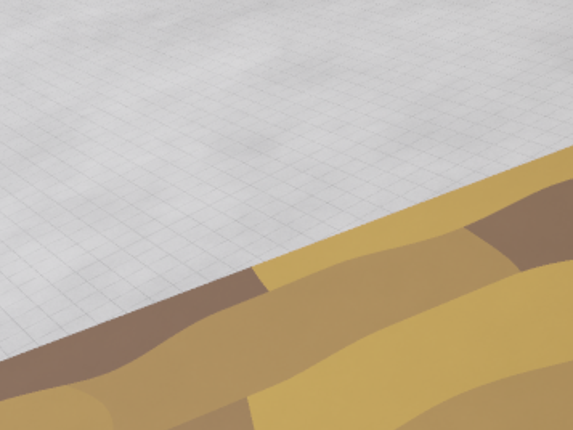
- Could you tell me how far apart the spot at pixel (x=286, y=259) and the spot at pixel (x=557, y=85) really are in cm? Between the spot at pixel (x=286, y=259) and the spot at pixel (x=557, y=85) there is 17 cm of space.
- 17 cm
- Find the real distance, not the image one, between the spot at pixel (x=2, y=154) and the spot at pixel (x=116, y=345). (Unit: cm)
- 21 cm
